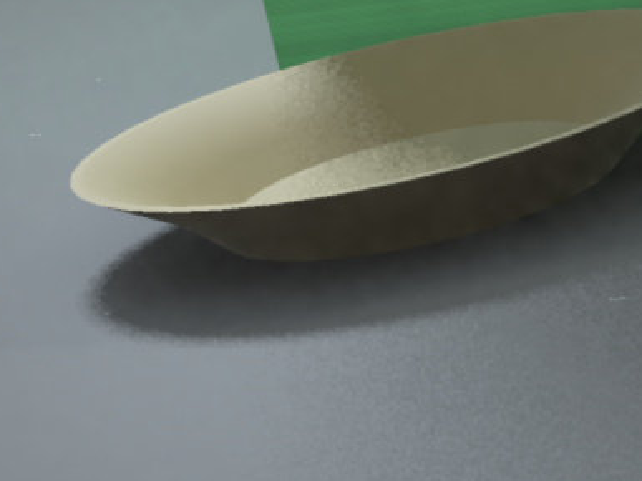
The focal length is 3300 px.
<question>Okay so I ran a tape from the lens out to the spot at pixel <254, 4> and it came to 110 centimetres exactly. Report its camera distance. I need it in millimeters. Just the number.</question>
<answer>1100</answer>
